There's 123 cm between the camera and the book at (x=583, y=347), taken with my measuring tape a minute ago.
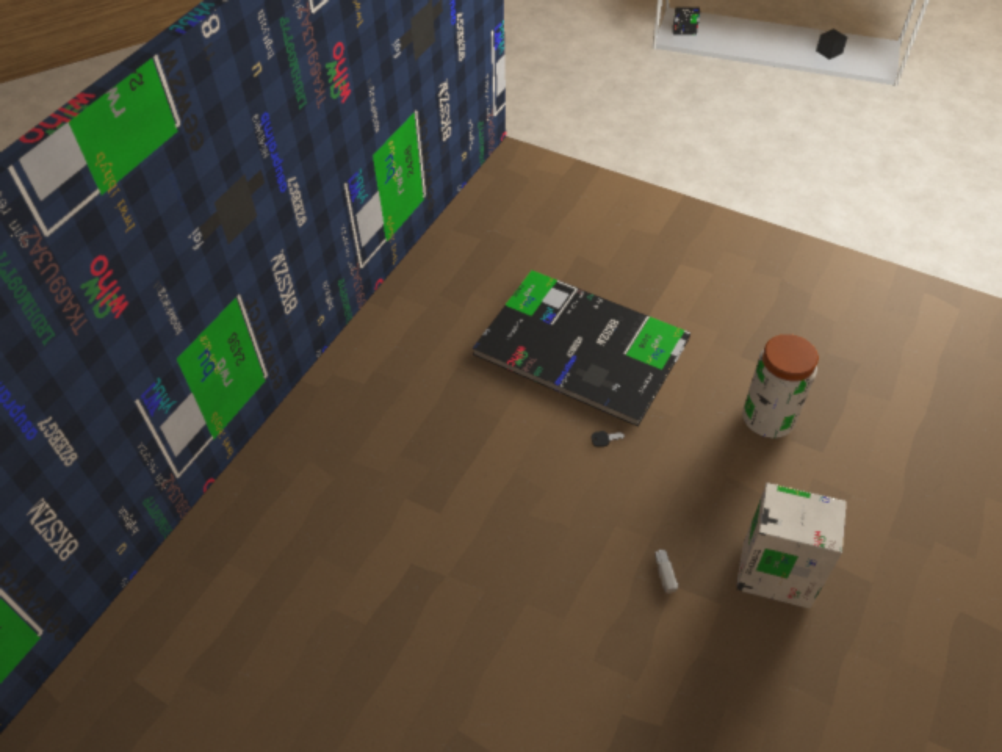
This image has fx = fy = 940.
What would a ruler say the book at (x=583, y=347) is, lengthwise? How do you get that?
Depth = 123.0 cm, as given
Endpoints: (502, 309), (664, 379)
Span in the image = √((664 − 502)² + (379 − 309)²) = 176 px
Physical span = depth × span in the image ÷ focal length = 123.0 × 176 ÷ 940 = 23.0 cm
